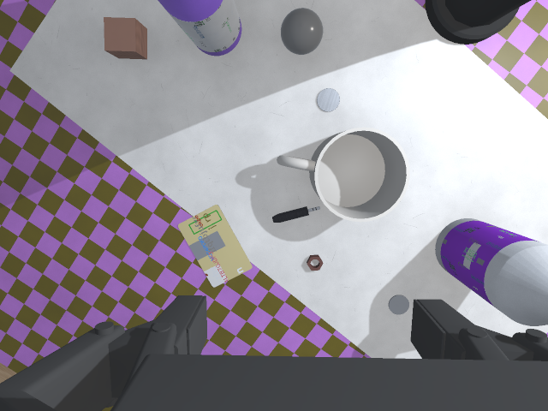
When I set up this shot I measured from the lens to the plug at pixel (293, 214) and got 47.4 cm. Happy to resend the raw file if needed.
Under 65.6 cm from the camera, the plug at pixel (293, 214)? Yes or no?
yes
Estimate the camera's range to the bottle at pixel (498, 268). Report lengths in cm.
34.8
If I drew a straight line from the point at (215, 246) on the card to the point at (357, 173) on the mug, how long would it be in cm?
21.2
